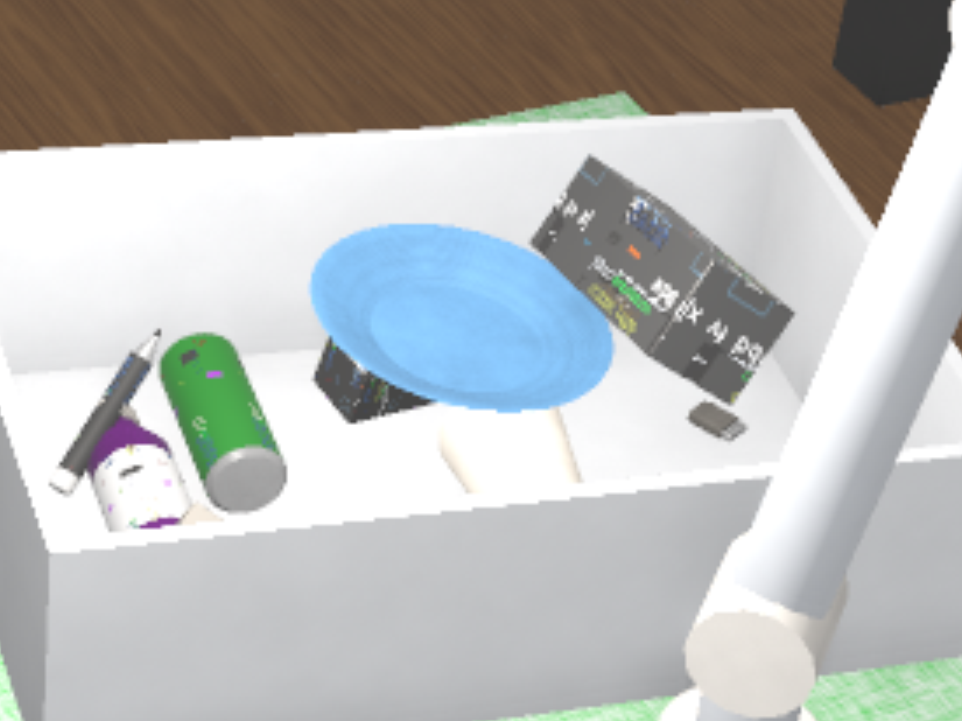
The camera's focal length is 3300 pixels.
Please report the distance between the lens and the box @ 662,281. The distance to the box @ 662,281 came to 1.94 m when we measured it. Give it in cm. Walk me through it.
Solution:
Distance ≈ 194.0 cm, as given
No estimate is needed, so the answer is 194.0 cm.
